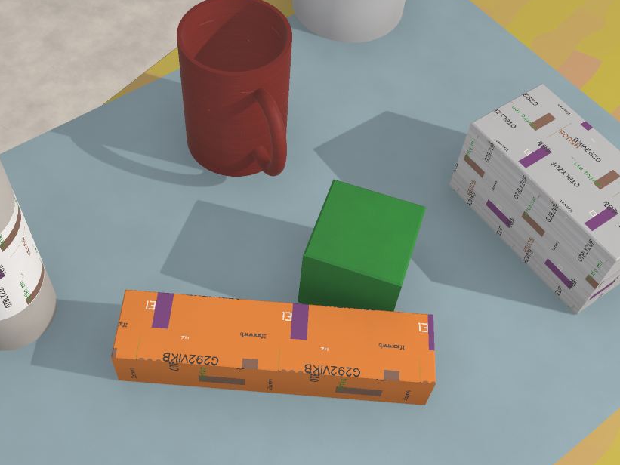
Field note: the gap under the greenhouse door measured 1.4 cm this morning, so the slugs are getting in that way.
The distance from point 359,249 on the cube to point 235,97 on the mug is 13.1 cm.
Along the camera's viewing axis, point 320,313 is 49.2 cm out.
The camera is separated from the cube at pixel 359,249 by 48.8 cm.
